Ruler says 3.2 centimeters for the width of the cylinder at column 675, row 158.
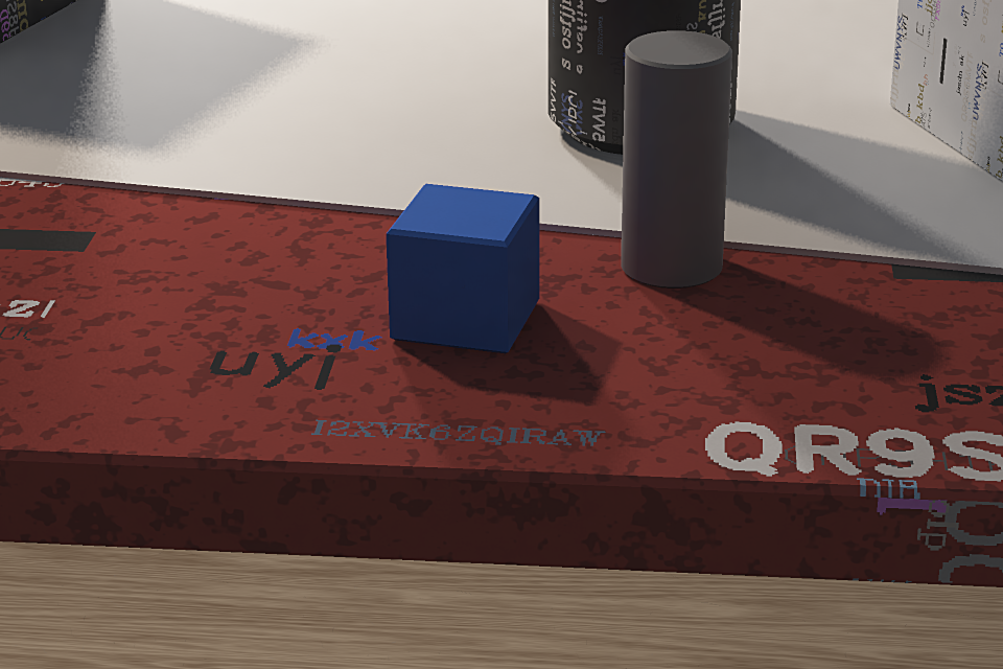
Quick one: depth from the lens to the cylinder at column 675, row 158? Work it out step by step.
Actual size ≈ 3.2 cm (from the question)
Edge pixels: (622, 158), (726, 160)
Apparent size = √((726 − 622)² + (160 − 158)²) = 104 px
Focal length ≈ 2080 px
Distance from the camera = focal length × actual size / apparent size = 2080 × 3.2 / 104 = 64.0 cm
